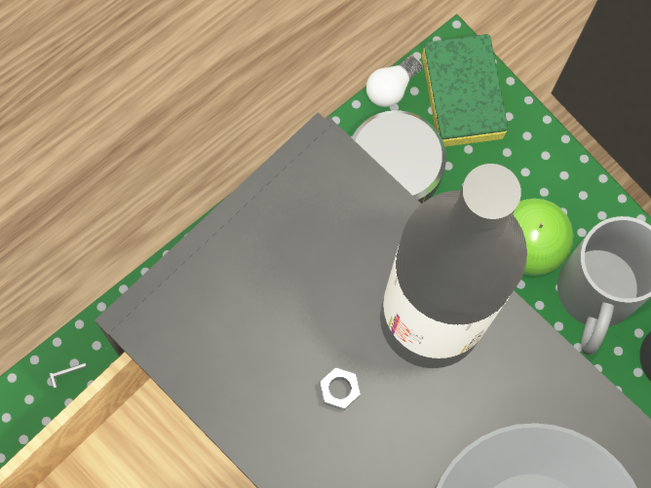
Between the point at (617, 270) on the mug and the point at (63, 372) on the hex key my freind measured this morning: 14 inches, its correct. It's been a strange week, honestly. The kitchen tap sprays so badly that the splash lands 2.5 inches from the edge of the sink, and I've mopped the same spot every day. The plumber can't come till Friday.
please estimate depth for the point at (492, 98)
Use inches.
33.8 inches

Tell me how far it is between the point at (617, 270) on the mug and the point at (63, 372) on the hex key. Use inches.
14 inches

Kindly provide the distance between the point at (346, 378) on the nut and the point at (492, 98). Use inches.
9.9 inches

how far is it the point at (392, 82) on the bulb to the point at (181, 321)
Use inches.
9.3 inches

